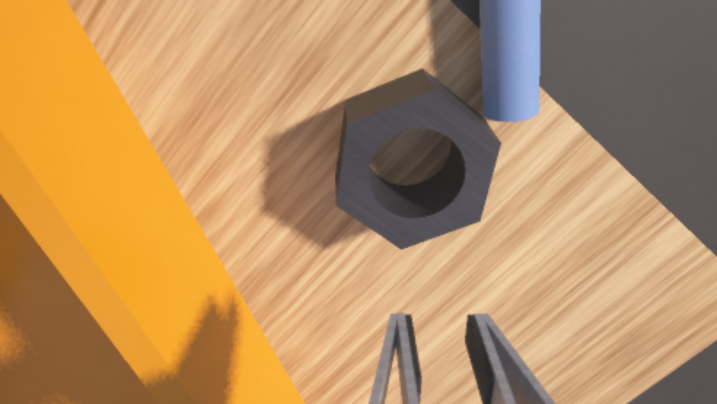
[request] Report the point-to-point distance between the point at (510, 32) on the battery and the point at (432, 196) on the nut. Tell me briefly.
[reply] approx 47 millimeters
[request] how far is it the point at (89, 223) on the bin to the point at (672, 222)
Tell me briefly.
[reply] 164 millimeters
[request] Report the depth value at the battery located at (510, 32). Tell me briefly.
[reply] 141 millimeters from the camera.
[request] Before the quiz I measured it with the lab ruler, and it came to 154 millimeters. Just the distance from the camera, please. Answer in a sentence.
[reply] That's 154 millimeters.
